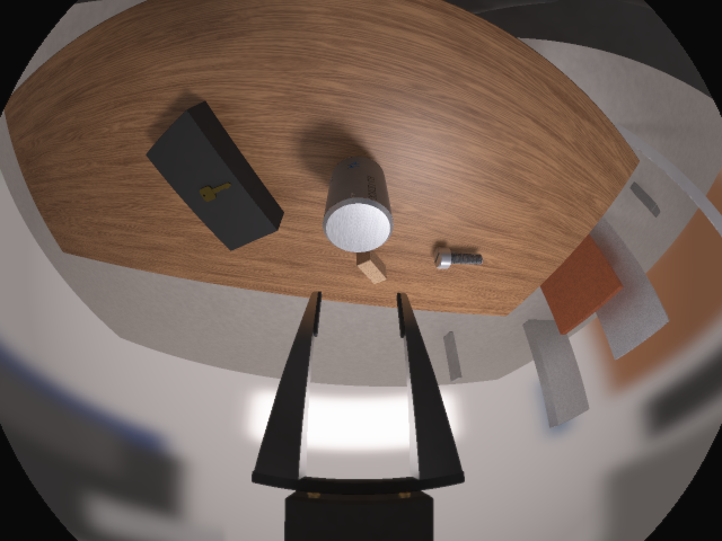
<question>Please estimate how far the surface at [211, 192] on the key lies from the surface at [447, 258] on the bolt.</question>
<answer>37.6 centimetres</answer>
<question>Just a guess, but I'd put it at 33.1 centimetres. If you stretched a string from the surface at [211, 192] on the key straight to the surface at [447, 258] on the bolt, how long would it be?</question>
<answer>37.6 centimetres</answer>
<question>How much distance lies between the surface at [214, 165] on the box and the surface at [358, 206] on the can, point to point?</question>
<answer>18.9 centimetres</answer>
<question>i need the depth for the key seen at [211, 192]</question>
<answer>26.8 centimetres</answer>
